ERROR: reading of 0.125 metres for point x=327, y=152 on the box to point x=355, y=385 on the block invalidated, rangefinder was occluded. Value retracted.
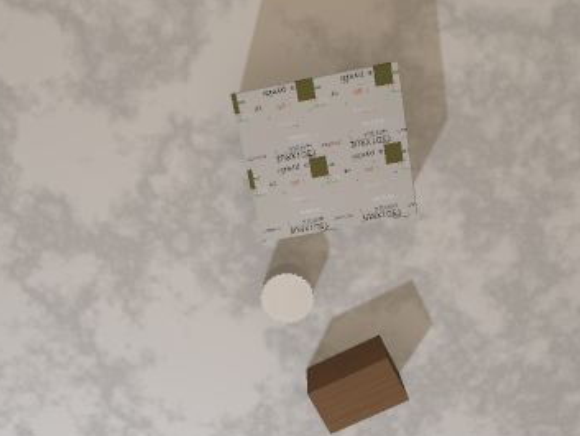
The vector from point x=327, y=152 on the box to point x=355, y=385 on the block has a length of 0.18 metres.
